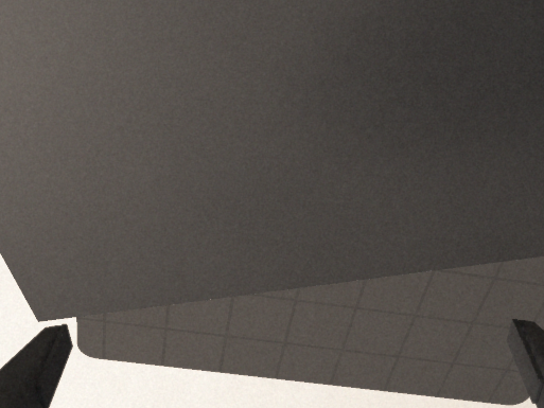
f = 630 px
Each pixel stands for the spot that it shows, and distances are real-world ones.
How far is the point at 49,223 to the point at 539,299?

26.8 cm

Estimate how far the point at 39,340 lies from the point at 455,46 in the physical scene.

13.8 cm

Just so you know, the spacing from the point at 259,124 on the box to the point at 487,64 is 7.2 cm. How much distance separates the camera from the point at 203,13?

18.3 cm

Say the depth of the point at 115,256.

23.4 cm

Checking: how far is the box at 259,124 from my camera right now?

20.2 cm

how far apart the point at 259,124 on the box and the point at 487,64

7.2 cm

